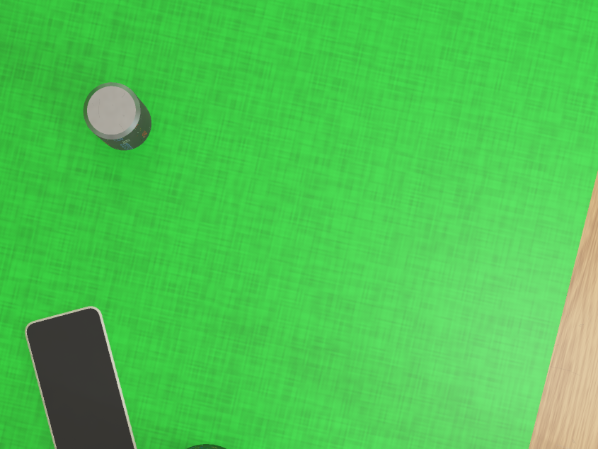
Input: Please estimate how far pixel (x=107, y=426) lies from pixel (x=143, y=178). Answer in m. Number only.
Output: 0.24
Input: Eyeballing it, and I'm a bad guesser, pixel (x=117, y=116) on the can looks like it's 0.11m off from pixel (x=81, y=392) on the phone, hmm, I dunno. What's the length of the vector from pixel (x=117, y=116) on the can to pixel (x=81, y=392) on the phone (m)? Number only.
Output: 0.29
